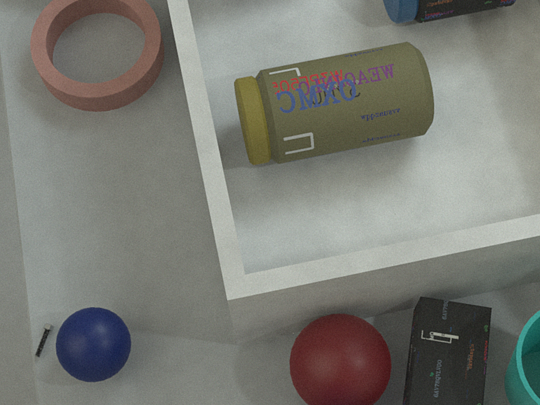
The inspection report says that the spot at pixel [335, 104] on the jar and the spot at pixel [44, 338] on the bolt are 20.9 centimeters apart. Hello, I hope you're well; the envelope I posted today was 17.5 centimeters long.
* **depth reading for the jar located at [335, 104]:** 52.9 centimeters
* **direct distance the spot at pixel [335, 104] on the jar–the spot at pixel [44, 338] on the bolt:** 20.9 centimeters
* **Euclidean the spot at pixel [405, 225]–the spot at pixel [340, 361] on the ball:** 11.2 centimeters
